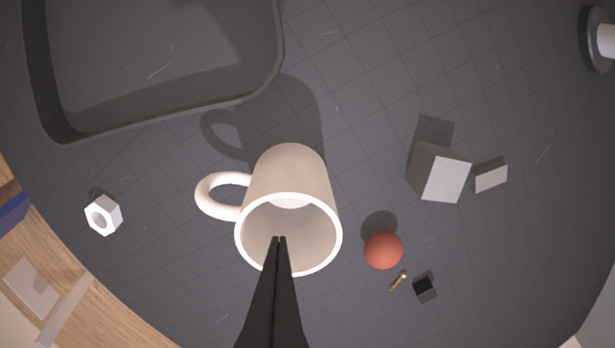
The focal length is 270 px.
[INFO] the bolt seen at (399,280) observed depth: 29.6 cm.
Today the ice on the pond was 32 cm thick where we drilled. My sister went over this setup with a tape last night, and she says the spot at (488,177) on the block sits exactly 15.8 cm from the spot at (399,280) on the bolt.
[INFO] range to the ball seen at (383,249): 23.4 cm.
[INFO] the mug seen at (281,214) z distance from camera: 23.4 cm.
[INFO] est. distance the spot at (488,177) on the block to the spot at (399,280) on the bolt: 15.8 cm.
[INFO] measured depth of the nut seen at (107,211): 22.4 cm.
